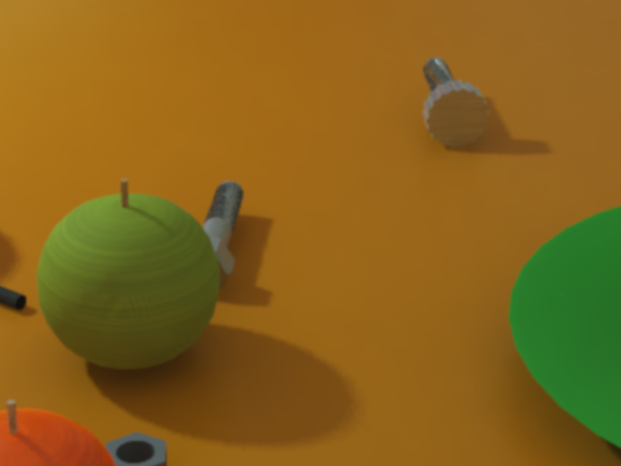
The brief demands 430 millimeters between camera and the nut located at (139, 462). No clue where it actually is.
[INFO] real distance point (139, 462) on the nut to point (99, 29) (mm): 380
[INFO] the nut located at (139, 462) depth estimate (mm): 575
